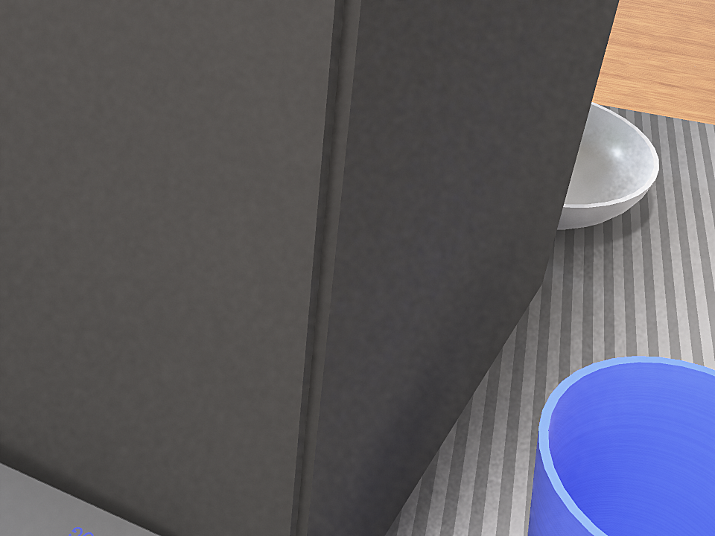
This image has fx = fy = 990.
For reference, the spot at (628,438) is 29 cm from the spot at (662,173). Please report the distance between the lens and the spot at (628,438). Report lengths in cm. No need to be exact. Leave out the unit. 31
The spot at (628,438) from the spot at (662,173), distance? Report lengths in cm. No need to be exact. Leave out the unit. 29
